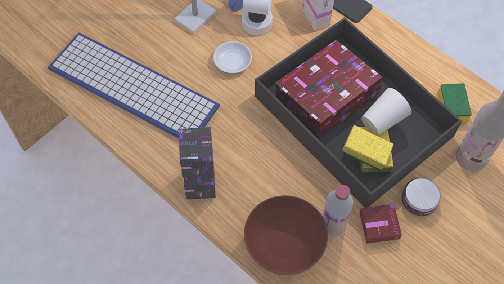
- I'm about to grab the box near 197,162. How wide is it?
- Roughly 7 cm
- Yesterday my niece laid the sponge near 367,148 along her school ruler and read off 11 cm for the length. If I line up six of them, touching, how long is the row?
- 66 cm
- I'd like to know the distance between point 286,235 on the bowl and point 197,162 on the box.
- Roughly 30 cm
